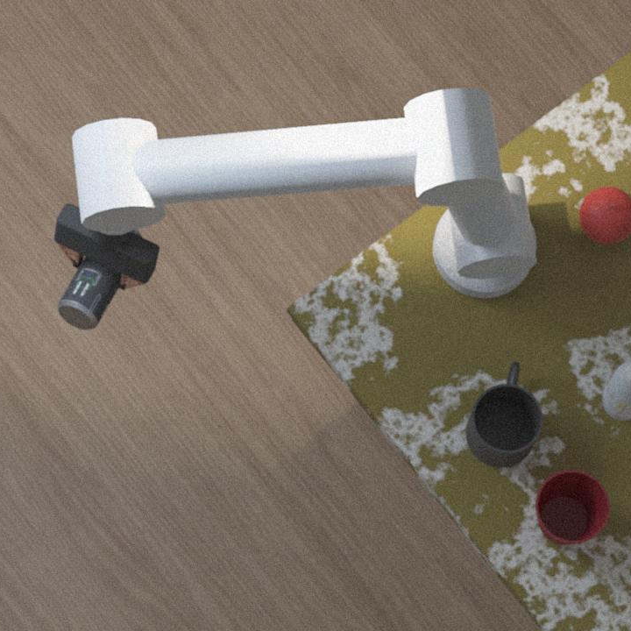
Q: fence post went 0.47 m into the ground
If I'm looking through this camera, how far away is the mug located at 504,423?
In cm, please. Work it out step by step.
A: Real size ≈ 9.9 cm
Edges: (474, 454), (533, 395)
Size in the image = √((533 − 474)² + (454 − 395)²) = 83 px
Focal length ≈ 2820 px
Depth = focal length × real size / size in the image = 2820 × 9.9 / 83 = 336.4 cm
